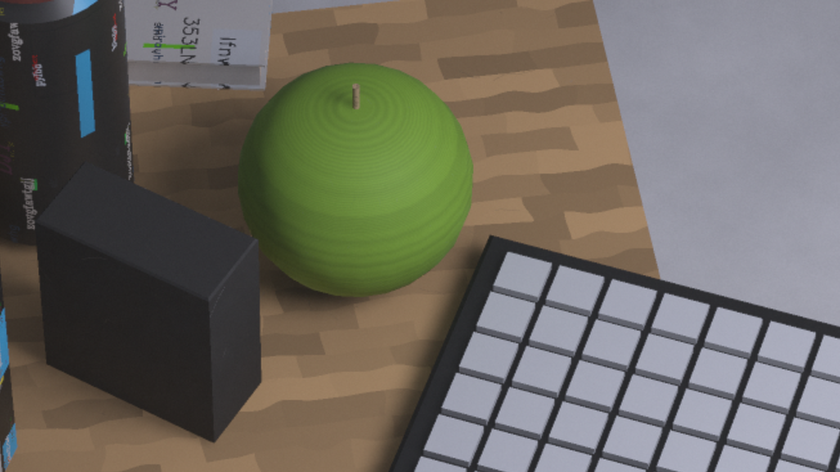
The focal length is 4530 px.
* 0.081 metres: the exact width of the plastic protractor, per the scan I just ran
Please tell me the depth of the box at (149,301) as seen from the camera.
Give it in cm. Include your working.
Actual size ≈ 8.4 cm
Endpoints: (36, 247), (260, 352)
Size in pixels = √((260 - 36)² + (352 - 247)²) = 247 px
Depth = focal length × actual size / size in pixels = 4530 × 8.4 / 247 = 154.1 cm
